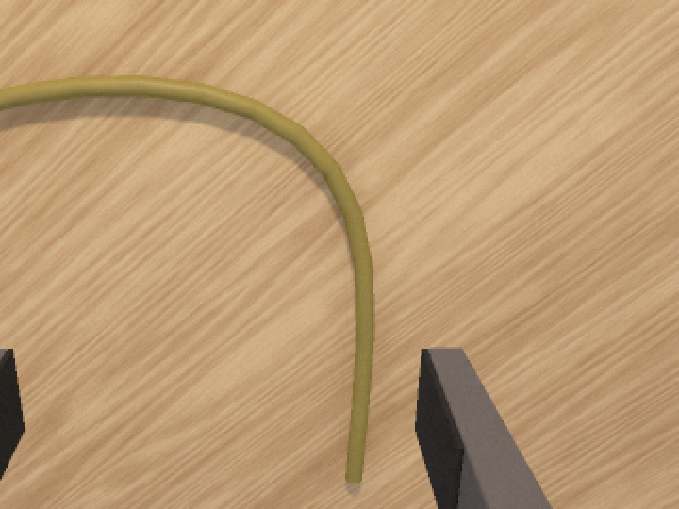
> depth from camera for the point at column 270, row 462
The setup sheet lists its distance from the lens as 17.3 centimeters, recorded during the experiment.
17.3 centimeters
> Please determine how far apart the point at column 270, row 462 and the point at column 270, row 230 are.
around 5.6 centimeters
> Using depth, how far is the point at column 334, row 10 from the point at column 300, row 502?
around 10.9 centimeters
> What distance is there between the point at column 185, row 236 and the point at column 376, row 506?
around 7.8 centimeters
